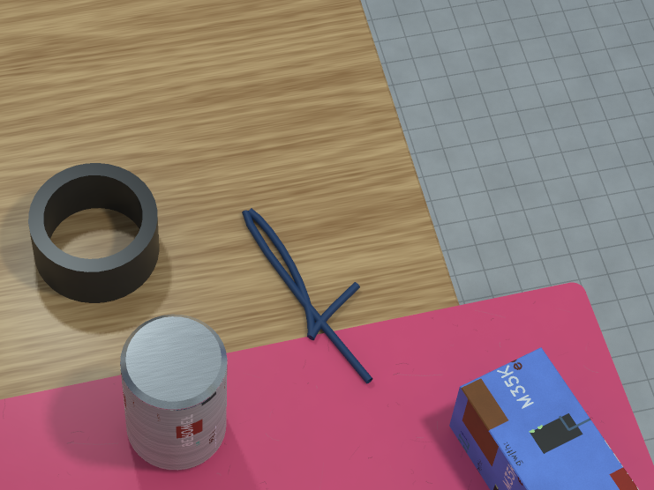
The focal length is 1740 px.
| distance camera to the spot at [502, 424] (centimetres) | 124 |
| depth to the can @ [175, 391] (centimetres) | 119 |
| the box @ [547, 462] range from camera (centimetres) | 123 |
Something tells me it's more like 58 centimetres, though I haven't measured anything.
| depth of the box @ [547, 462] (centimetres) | 123 |
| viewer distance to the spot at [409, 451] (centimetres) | 130 |
